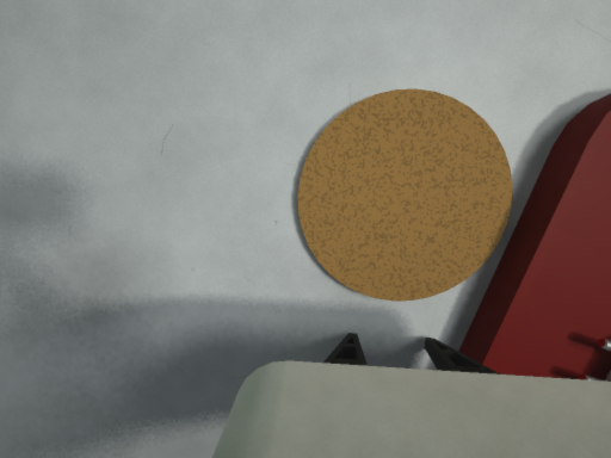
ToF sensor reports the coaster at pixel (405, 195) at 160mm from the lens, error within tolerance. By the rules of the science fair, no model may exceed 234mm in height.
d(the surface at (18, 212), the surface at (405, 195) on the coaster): 220mm
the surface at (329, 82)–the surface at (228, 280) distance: 122mm
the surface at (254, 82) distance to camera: 159mm
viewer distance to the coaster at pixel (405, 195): 160mm
